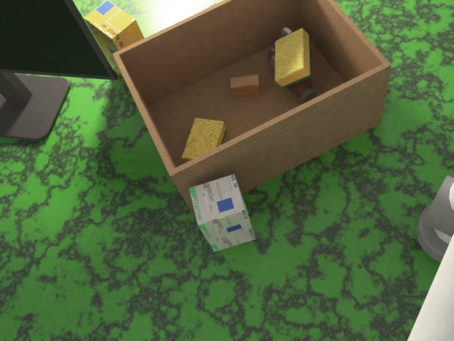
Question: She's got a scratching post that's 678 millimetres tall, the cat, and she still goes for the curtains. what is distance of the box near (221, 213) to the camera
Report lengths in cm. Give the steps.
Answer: True size ≈ 7.9 cm
Endpoints: (197, 221), (245, 206)
Size in the image = √((245 − 197)² + (221 − 206)²) = 50 px
Focal length ≈ 490 px
Distance from the camera = focal length × true size / size in the image = 490 × 7.9 / 50 = 77.4 cm
